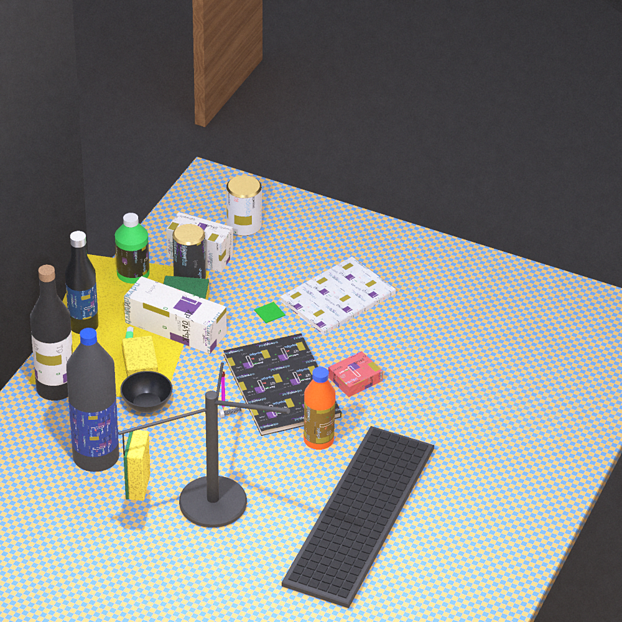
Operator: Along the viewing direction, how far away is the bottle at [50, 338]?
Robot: 14.1ft
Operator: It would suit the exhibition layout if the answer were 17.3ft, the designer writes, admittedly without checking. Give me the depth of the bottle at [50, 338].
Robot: 14.1ft
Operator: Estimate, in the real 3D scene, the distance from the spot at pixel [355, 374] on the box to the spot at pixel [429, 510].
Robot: 1.2ft
